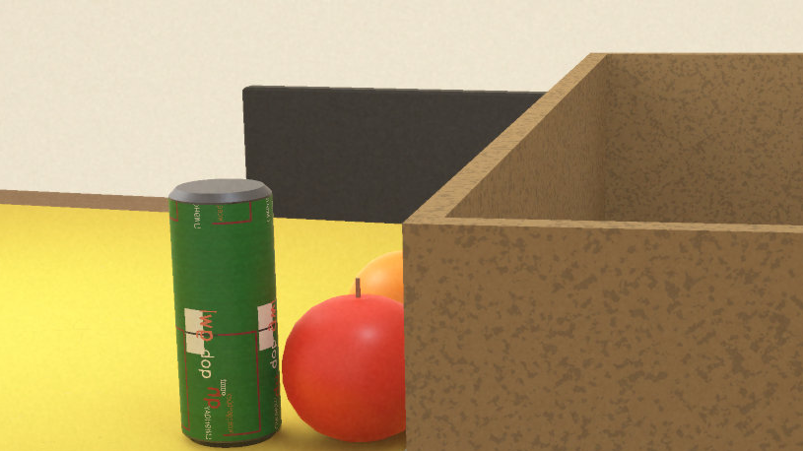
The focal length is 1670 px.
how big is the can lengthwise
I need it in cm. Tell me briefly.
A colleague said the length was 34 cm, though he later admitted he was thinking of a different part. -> 13.8 cm.
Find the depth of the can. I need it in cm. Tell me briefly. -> Maybe 84.7 cm.
